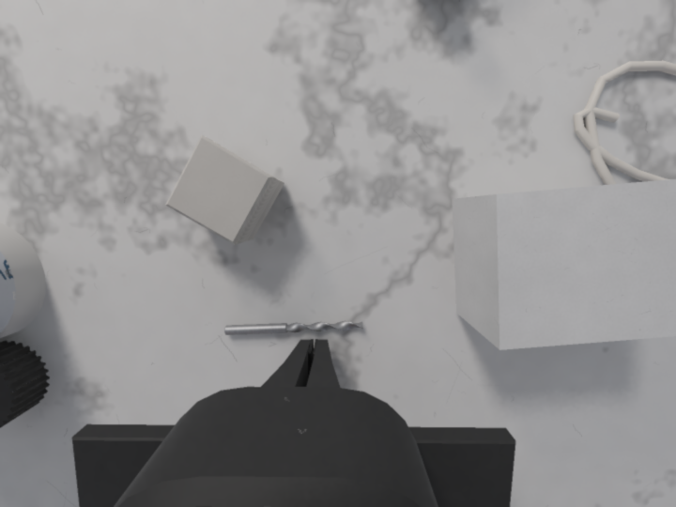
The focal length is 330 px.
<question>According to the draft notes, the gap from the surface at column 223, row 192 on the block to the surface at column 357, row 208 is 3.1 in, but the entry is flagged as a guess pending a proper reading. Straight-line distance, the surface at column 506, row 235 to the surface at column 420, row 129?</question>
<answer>Roughly 2.6 in.</answer>
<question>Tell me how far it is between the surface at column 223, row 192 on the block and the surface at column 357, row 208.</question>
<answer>Roughly 2.4 in.</answer>
